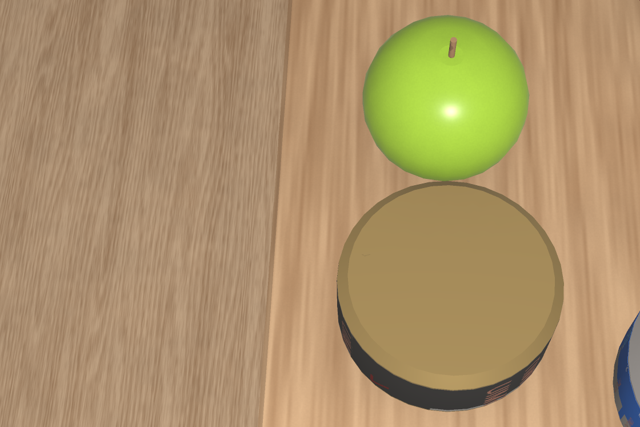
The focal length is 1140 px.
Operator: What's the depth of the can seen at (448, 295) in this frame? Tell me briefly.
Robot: Approximately 42.1 cm.
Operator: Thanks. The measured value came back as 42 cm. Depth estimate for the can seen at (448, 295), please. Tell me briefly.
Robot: According to the information above, 42 cm.
